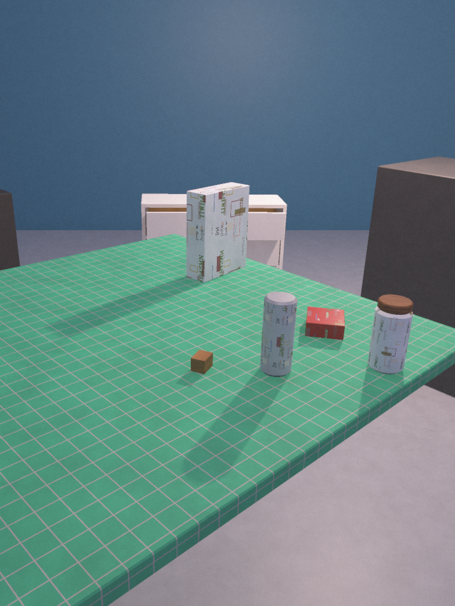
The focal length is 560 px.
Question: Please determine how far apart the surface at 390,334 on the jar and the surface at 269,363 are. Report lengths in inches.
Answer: Roughly 8 in.

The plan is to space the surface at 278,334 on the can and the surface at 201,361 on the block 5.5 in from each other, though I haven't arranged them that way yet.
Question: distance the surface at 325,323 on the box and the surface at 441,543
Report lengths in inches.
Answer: Roughly 36 in.

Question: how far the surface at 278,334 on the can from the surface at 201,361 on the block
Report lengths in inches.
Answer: Roughly 5.3 in.

